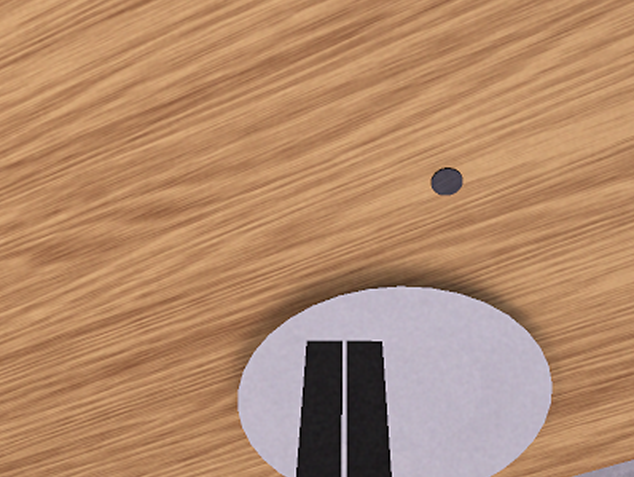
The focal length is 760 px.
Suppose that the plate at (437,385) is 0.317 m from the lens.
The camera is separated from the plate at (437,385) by 0.317 m.
